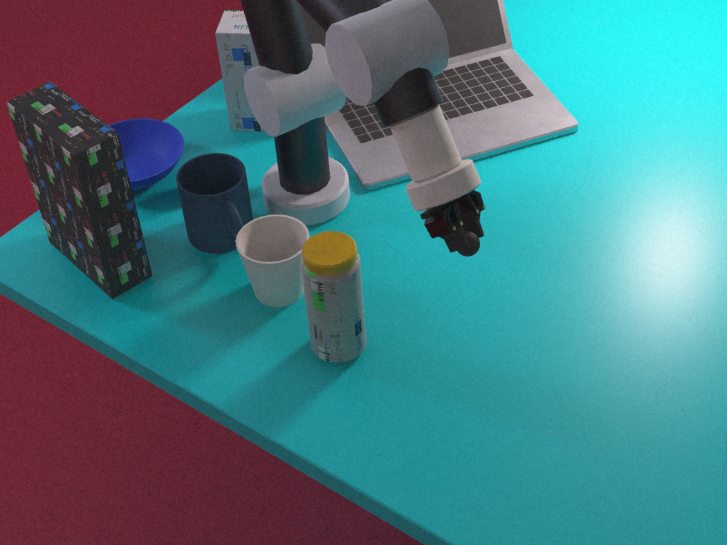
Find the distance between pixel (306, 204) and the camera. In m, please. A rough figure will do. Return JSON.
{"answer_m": 1.5}
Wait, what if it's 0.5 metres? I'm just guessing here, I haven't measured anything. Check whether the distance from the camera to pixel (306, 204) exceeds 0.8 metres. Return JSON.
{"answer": true}
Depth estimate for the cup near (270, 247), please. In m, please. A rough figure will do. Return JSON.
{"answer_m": 1.5}
